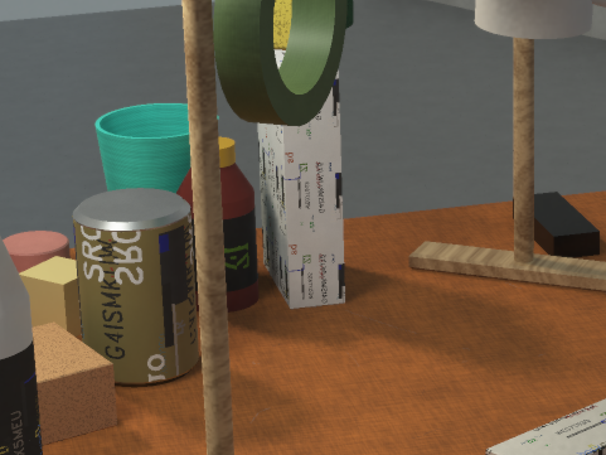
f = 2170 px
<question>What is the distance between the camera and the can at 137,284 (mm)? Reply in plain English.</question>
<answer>The distance between the lens and the can at 137,284 is 1331 mm.</answer>
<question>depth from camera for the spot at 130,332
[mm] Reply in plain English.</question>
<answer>Relative to the camera, the spot at 130,332 sits at a depth of 1341 mm.</answer>
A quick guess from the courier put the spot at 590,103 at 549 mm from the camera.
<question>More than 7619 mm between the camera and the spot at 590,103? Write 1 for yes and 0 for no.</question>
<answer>0</answer>
